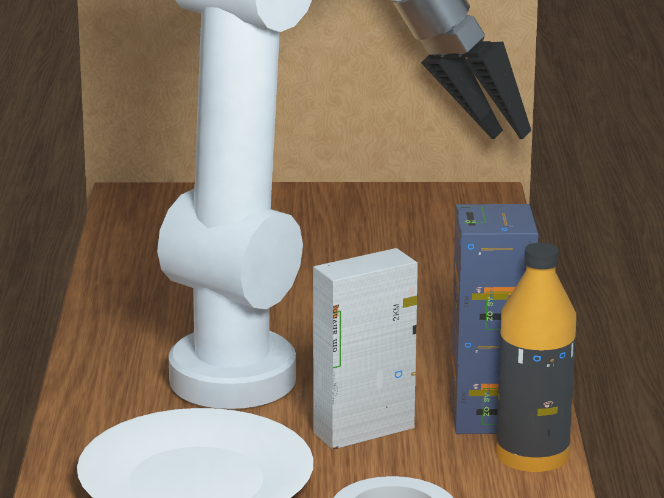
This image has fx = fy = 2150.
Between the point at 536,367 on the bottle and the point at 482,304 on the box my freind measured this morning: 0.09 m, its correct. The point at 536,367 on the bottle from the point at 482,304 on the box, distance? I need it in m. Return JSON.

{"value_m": 0.09}

